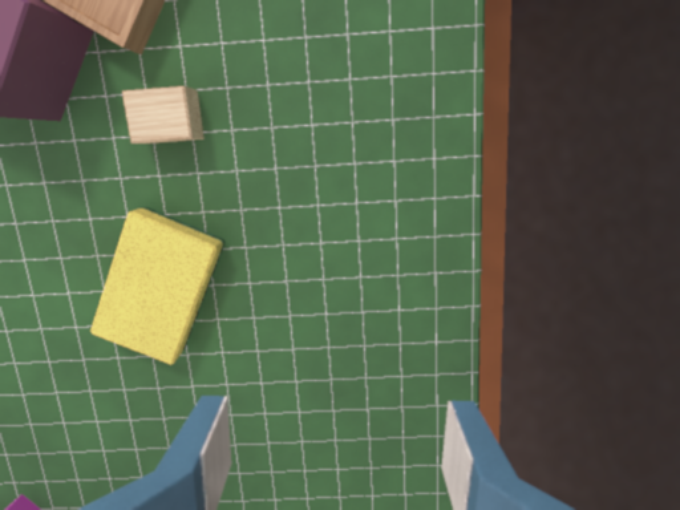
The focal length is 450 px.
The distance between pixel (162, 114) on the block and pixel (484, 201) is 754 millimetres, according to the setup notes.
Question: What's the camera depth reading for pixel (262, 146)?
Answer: About 251 millimetres.

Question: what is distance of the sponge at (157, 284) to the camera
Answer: About 251 millimetres.

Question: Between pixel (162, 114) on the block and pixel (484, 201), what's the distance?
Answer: 754 millimetres.

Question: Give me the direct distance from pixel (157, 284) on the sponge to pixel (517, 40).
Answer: About 771 millimetres.

